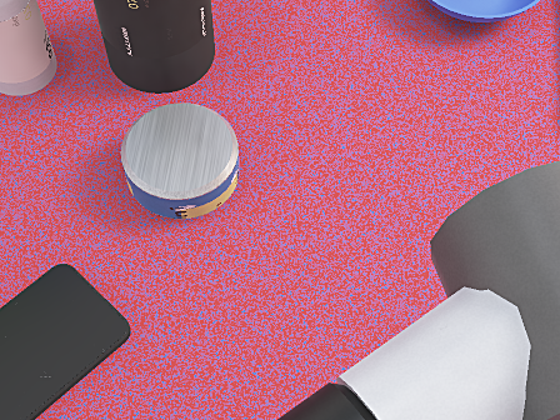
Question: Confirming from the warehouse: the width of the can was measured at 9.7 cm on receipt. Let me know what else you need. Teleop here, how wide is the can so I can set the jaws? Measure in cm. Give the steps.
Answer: Real size = 9.7 cm, as given
There's nothing to calculate: the width is 9.7 cm.
